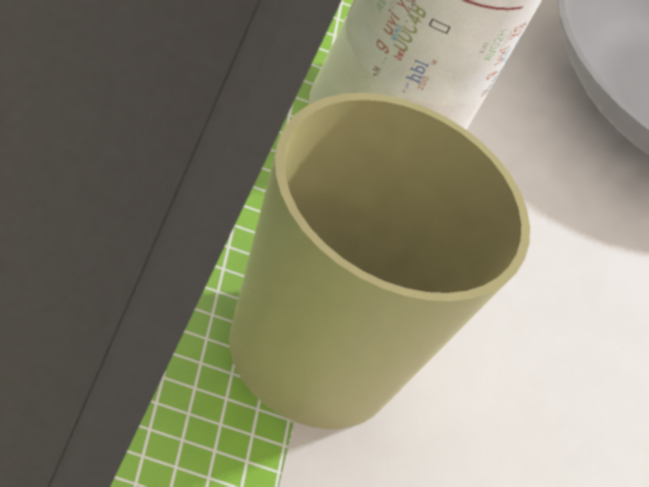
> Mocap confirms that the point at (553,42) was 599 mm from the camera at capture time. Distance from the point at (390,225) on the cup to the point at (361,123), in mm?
32 mm.
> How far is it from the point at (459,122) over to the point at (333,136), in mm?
79 mm.
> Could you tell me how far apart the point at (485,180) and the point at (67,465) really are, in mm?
187 mm.
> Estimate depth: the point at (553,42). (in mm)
599 mm.
